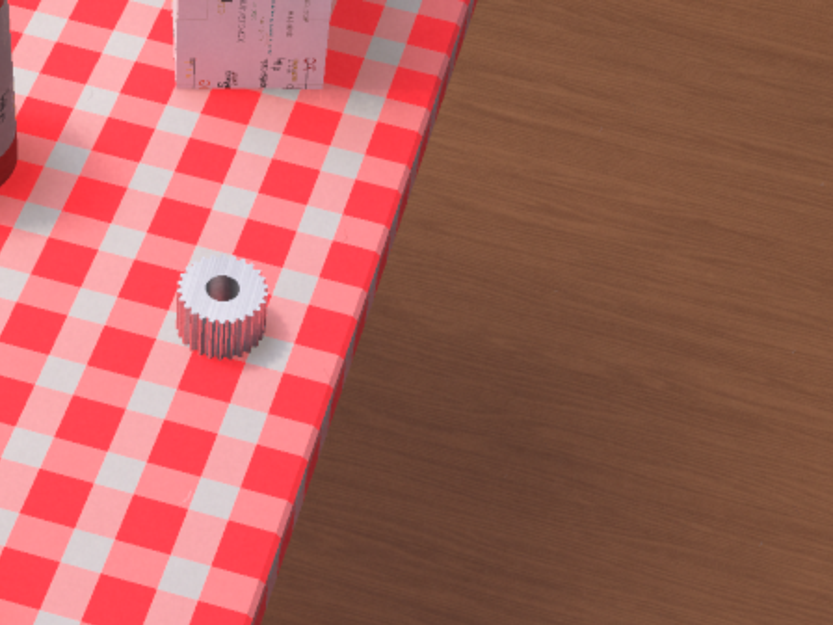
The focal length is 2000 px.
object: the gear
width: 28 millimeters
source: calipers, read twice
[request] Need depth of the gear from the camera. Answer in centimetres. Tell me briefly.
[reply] Depth: 62.8 cm.
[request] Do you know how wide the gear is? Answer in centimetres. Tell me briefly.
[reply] 2.8 cm
